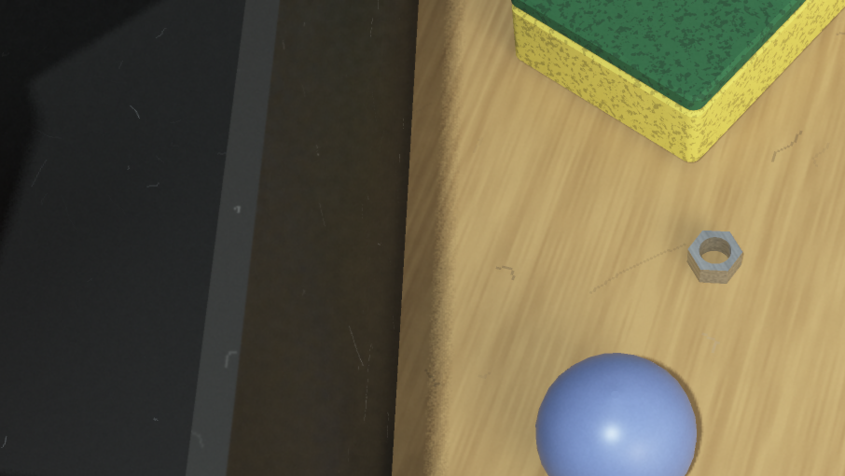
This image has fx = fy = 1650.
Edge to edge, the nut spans 15 millimetres.
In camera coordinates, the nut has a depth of 456 millimetres.
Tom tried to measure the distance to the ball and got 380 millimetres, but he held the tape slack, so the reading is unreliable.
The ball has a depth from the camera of 391 millimetres.
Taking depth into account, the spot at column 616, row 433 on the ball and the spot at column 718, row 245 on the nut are 88 millimetres apart.
